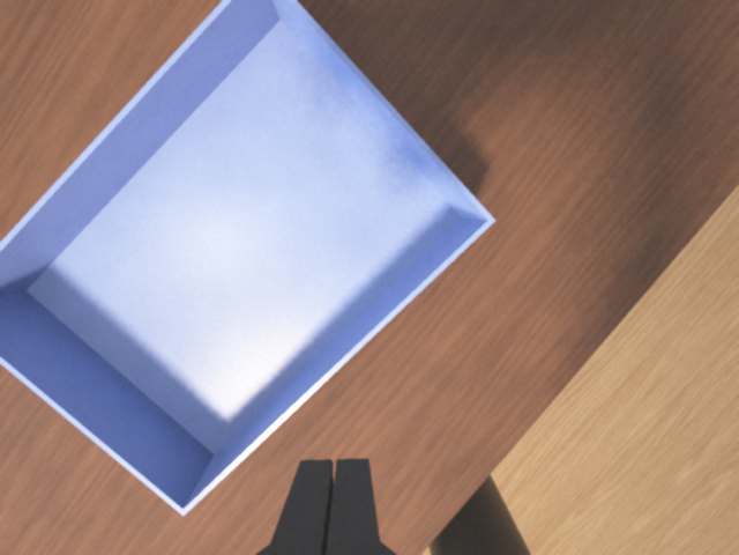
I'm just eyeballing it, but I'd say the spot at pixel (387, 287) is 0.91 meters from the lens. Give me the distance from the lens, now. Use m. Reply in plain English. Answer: The camera sees the spot at pixel (387, 287) at a depth of 0.291 meters.
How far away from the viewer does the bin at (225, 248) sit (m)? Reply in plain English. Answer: The bin at (225, 248) sits 0.283 meters from the camera.
